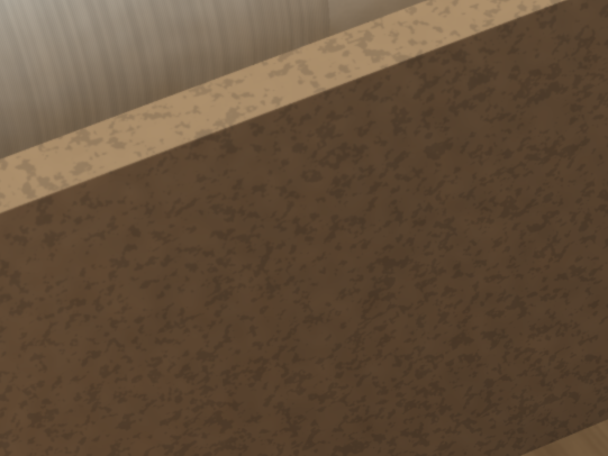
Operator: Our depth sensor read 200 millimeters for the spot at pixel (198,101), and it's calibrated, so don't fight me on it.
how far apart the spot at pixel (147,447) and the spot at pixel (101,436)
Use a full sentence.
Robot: Measured point to point, the spot at pixel (147,447) and the spot at pixel (101,436) are 5 millimeters apart.
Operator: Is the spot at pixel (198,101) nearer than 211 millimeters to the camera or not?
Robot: yes
